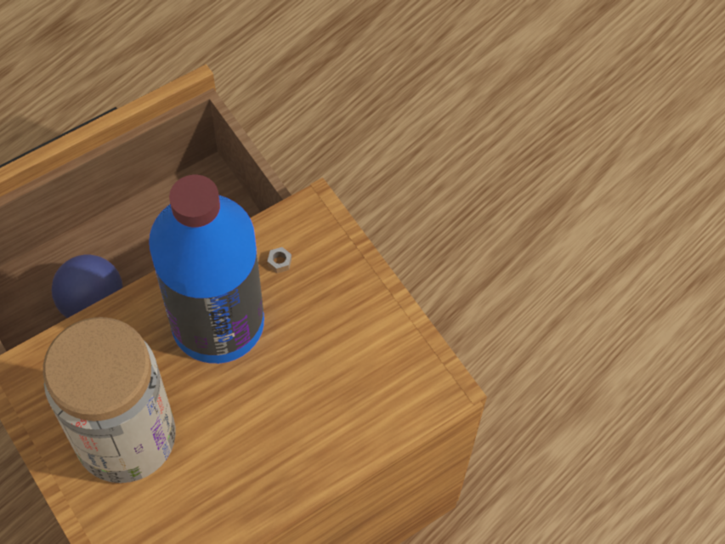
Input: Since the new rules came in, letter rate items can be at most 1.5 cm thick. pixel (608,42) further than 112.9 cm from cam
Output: Yep.
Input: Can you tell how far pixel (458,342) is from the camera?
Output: 122.3 cm.
